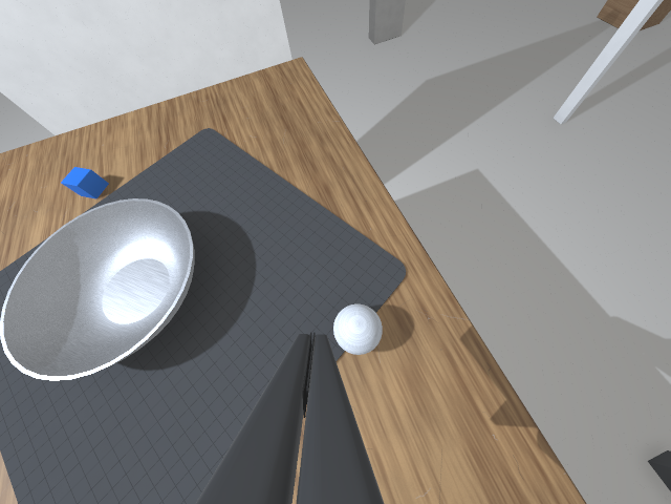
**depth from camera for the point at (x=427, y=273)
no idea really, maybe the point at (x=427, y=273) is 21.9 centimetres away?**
27.1 centimetres

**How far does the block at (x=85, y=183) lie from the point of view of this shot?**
34.3 centimetres

